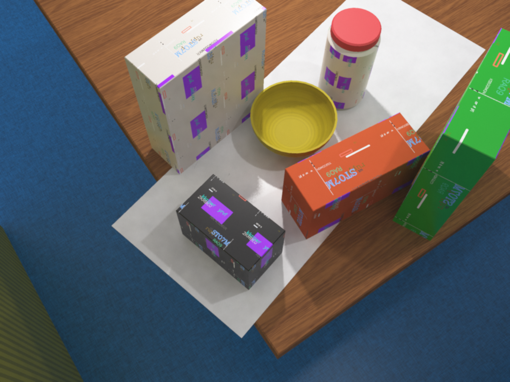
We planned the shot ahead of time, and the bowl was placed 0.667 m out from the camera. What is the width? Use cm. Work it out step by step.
Depth ≈ 66.7 cm (given)
Endpoints: (250, 118), (337, 118)
Size in the image = 337 - 250 = 87 px
Focal length ≈ 560 px
Actual size = depth * size in the image / focal length = 66.7 * 87 / 560 = 10.4 cm
